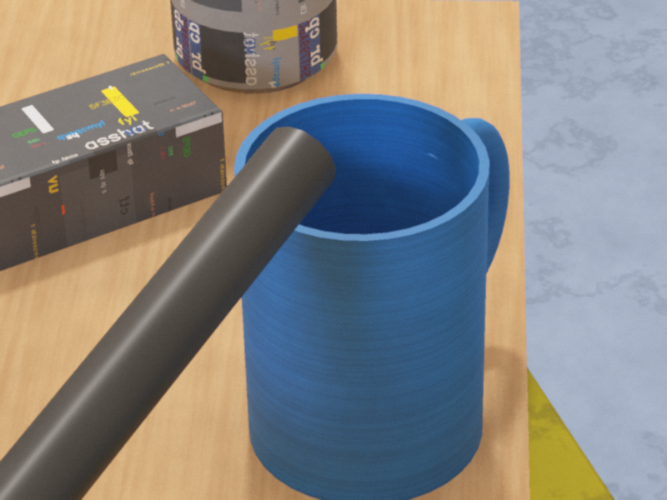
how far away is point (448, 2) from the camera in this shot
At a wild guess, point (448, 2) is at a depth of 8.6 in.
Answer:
Its depth is about 38.1 in.
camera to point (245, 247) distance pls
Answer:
The camera is 24.2 in from point (245, 247).
